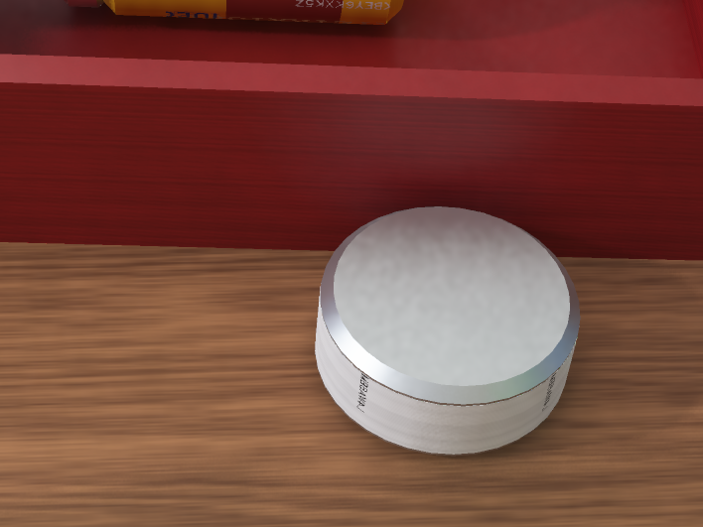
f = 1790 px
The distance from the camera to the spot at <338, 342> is 56.4 cm.
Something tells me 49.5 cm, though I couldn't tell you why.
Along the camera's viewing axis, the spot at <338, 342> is 56.4 cm out.
